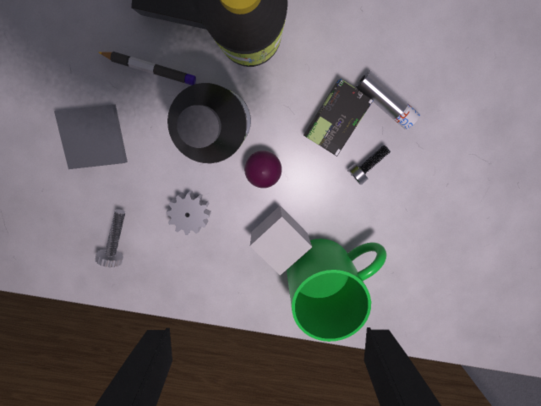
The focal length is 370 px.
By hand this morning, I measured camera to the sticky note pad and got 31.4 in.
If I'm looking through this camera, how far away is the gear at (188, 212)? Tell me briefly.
15.9 in from the camera.

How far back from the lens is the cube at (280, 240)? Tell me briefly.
Approximately 15.1 in.

